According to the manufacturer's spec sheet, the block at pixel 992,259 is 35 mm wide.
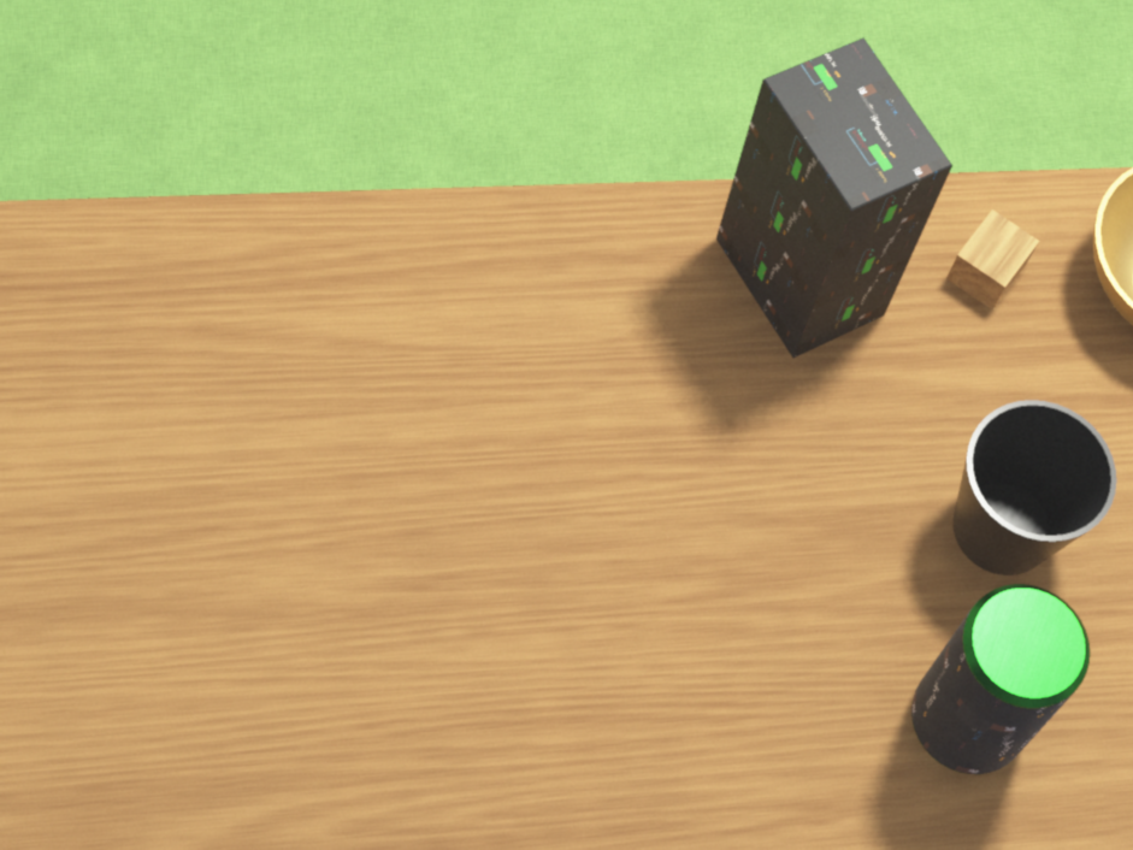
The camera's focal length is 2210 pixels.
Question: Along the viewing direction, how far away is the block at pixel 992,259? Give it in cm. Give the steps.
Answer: Actual span = 3.5 cm (as stated)
Endpoints: (967, 242), (1017, 276)
Span in pixels = √((1017 − 967)² + (276 − 242)²) = 60 px
Depth = focal length × actual span ÷ span in pixels = 2210 × 3.5 ÷ 60 = 128.9 cm
